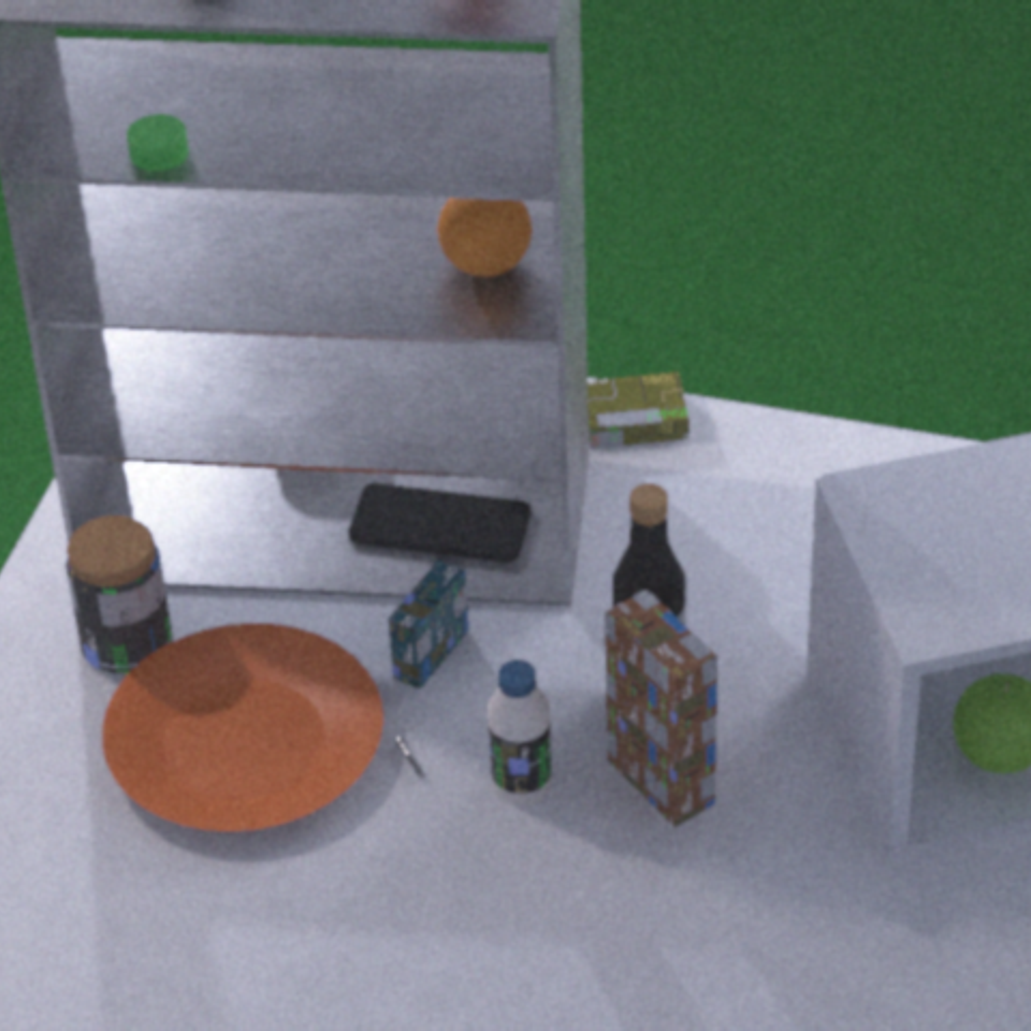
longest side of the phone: 0.15 metres
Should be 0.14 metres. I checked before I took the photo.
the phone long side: 0.14 metres
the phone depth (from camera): 2.5 metres
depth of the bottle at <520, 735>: 2.24 metres
